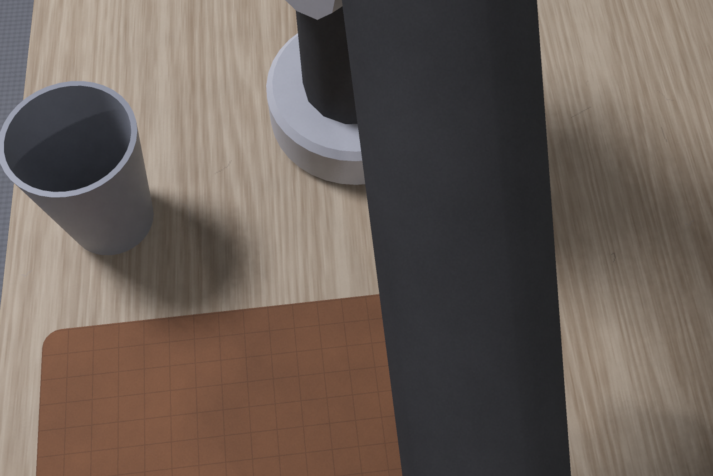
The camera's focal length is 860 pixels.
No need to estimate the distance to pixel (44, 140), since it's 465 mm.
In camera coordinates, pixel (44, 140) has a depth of 465 mm.
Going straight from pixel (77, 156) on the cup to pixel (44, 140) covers 27 mm.
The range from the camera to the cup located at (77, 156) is 490 mm.
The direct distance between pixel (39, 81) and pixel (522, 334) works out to 403 mm.
